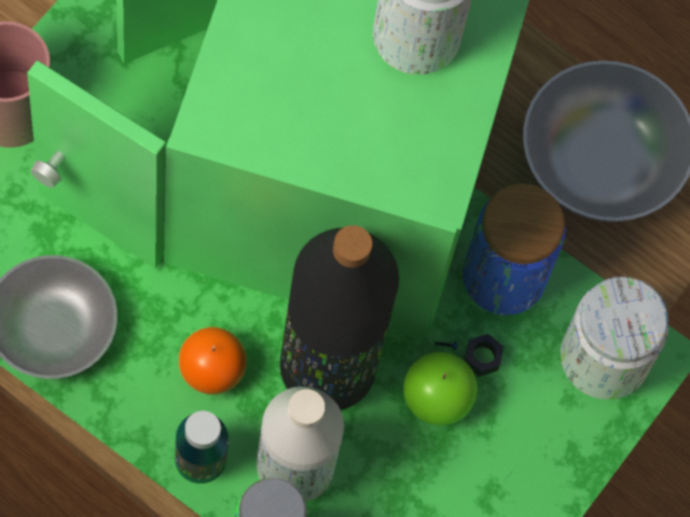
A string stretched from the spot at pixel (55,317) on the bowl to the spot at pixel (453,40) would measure 0.48 metres.
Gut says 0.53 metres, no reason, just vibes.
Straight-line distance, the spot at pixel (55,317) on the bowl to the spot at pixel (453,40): 0.48 metres.
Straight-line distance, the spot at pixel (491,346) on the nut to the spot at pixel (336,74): 0.34 metres.
